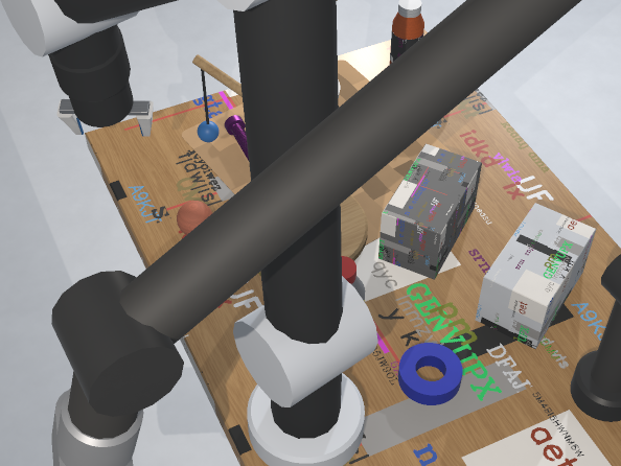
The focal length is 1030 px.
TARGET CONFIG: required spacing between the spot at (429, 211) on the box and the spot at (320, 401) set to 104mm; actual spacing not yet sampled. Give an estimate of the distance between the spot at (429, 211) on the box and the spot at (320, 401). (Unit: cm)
28.3 centimeters

